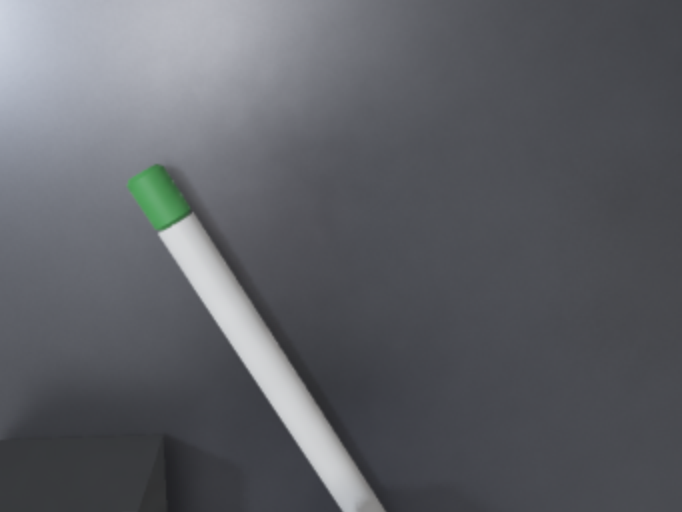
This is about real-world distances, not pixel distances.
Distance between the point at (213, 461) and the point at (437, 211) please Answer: 0.081 metres.
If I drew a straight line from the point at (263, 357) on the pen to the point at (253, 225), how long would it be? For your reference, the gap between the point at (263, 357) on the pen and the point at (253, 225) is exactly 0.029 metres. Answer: 0.029 metres.
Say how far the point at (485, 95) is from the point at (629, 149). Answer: 0.037 metres.
